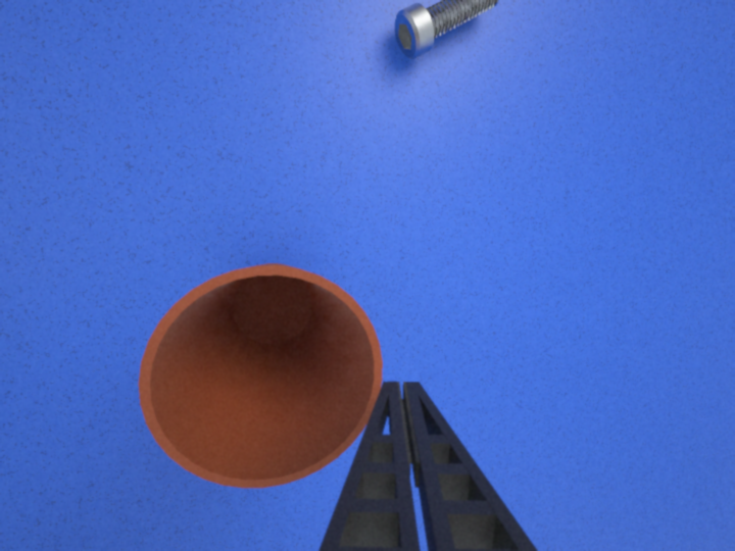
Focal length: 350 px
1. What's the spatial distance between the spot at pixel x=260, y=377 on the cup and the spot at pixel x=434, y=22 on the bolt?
About 214 mm apart.
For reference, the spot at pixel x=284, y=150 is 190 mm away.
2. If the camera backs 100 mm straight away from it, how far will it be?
That would be 290 mm.
